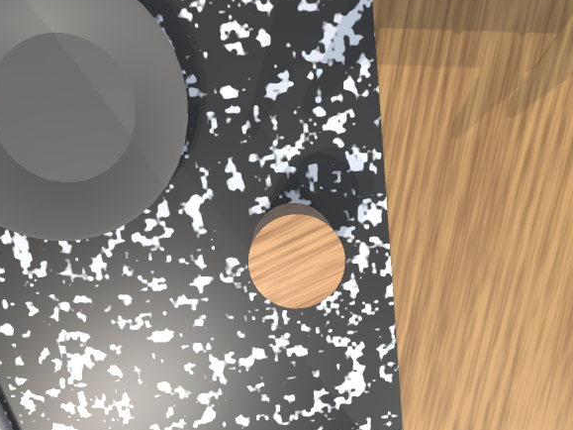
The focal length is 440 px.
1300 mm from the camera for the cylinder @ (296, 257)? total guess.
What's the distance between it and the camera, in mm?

235 mm

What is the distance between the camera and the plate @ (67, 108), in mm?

262 mm

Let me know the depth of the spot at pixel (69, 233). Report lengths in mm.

261 mm

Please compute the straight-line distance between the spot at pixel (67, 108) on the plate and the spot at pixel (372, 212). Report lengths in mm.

195 mm

